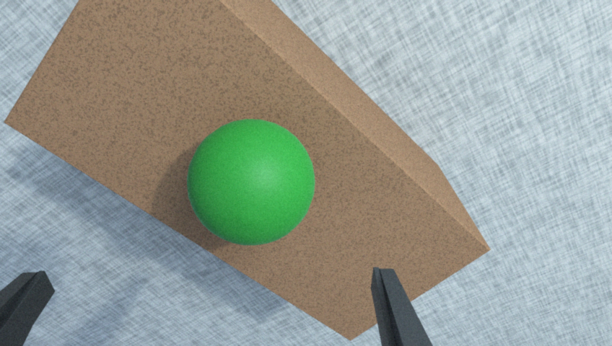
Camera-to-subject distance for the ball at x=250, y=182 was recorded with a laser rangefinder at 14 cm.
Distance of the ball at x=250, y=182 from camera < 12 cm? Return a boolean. False
